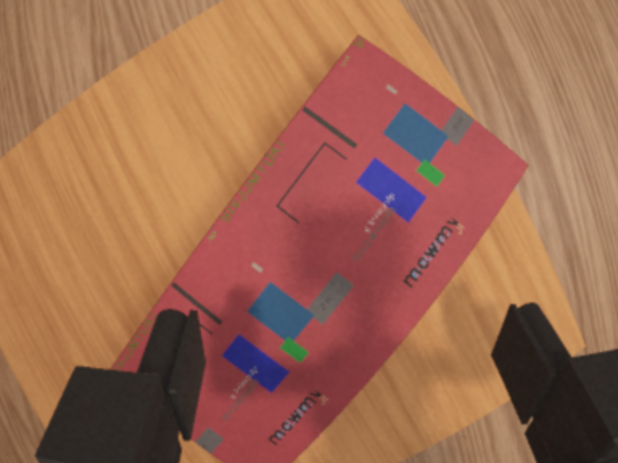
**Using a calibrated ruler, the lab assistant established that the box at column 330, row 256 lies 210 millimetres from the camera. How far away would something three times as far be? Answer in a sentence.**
Going by the figure you gave, it's 630 millimetres.

